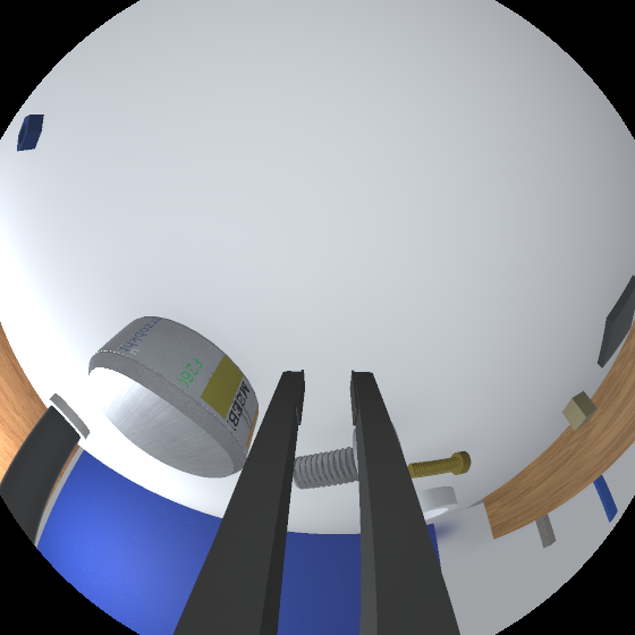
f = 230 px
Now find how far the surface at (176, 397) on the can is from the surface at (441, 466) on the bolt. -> 0.166 m
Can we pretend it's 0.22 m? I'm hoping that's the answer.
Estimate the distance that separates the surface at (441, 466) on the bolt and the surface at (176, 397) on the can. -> 0.166 m
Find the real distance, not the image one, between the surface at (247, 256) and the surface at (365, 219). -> 0.039 m
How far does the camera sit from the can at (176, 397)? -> 0.058 m
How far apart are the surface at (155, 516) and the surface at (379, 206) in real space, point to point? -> 0.719 m
